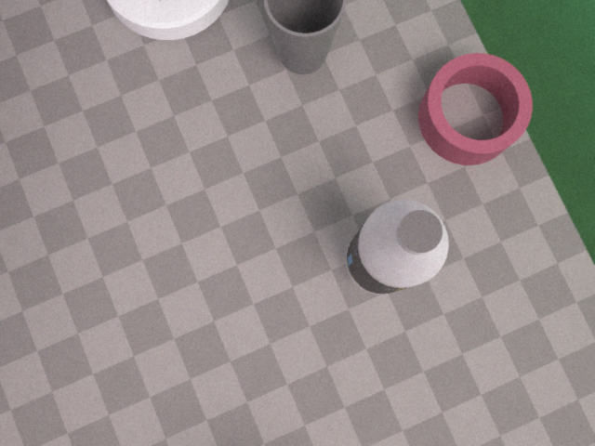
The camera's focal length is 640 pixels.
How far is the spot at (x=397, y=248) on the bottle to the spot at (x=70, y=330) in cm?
Approx. 35.1 cm
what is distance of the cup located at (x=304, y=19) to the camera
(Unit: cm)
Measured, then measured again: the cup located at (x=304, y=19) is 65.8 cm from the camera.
65.8 cm
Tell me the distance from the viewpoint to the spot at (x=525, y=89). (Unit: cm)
Approx. 62.2 cm
